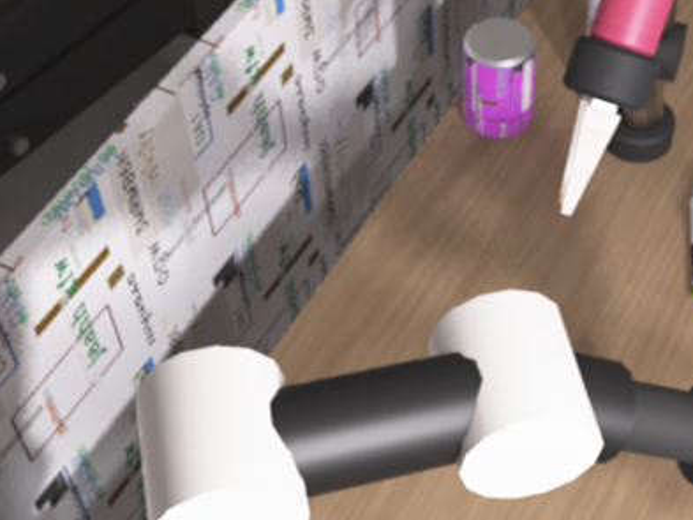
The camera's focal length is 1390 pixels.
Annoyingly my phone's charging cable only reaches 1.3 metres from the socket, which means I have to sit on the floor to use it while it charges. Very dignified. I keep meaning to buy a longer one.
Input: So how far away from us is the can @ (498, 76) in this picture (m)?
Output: 1.418 m
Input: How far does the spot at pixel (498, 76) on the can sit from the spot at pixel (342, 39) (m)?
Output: 0.209 m
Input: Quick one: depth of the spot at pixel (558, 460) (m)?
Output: 0.846 m
